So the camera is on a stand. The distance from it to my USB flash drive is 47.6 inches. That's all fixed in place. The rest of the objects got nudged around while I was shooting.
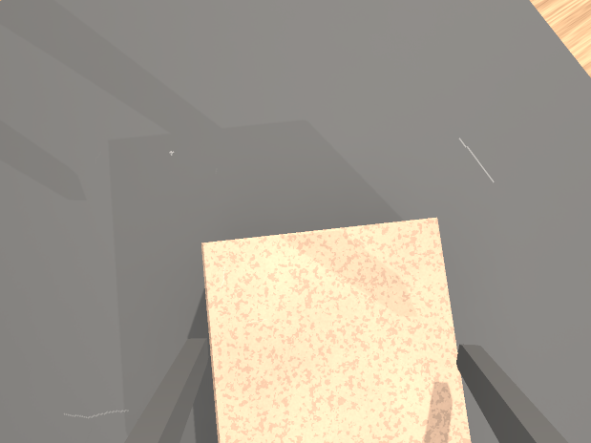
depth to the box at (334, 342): 4.4 inches
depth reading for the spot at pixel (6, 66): 5.9 inches
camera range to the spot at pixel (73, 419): 5.3 inches
